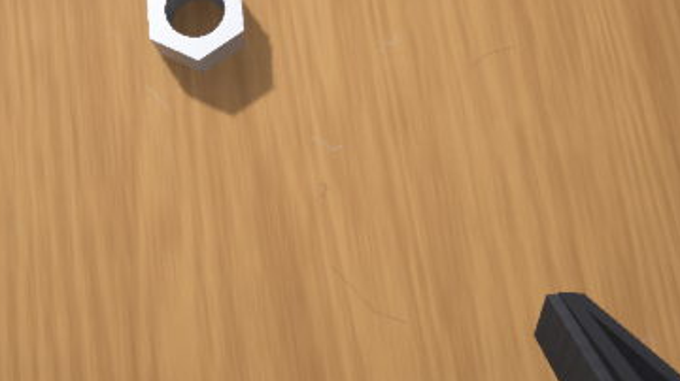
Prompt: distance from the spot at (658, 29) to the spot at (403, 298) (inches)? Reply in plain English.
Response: In the real scene, the spot at (658, 29) and the spot at (403, 298) are separated by 4.4 inches, point to point.

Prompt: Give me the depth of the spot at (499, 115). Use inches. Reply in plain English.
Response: The distance from the camera to the spot at (499, 115) is 6.8 inches.

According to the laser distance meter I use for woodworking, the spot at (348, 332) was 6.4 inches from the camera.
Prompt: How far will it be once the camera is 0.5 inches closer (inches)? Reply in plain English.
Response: That comes to 5.9 inches.

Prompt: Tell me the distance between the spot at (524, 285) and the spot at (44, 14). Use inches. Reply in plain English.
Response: The vector from the spot at (524, 285) to the spot at (44, 14) has a length of 6.2 inches.

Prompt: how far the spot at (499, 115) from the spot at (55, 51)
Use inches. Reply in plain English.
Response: Going straight from the spot at (499, 115) to the spot at (55, 51) covers 5.1 inches.

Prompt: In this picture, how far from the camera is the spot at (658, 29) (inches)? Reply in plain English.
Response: The depth at the spot at (658, 29) is 7.1 inches.

